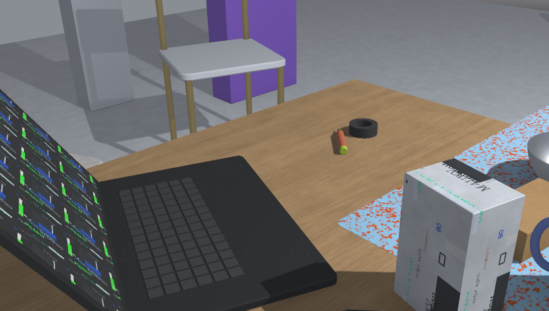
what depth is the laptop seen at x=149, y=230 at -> The laptop seen at x=149, y=230 is at a depth of 73.3 centimetres.
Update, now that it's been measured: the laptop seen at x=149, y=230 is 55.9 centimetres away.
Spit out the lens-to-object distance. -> The depth at the laptop seen at x=149, y=230 is 55.9 centimetres.
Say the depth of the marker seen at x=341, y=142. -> Seen from the camera, the marker seen at x=341, y=142 lies at a depth of 74 centimetres.
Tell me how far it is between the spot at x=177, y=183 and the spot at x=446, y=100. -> As the crow flies, the spot at x=177, y=183 to the spot at x=446, y=100 is 189.5 centimetres.
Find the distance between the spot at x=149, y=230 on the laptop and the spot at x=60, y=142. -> As the crow flies, the spot at x=149, y=230 on the laptop to the spot at x=60, y=142 is 160.1 centimetres.
